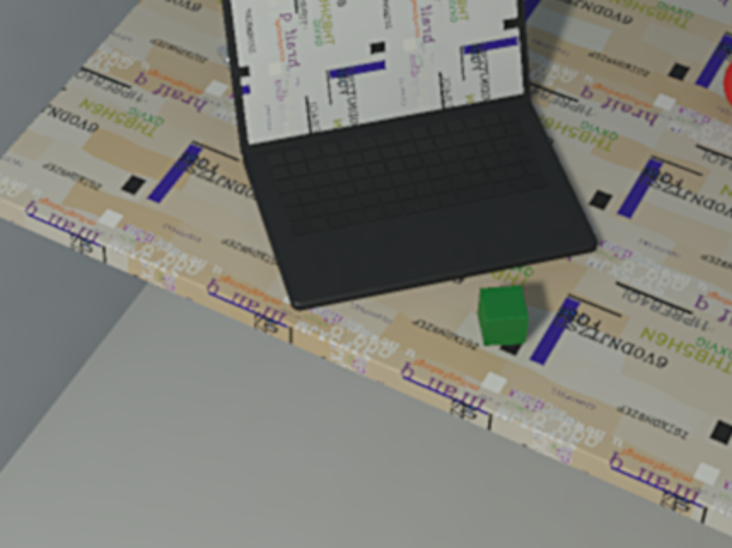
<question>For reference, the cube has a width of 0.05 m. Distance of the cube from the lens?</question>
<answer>2.27 m</answer>
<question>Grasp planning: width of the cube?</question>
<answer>0.05 m</answer>
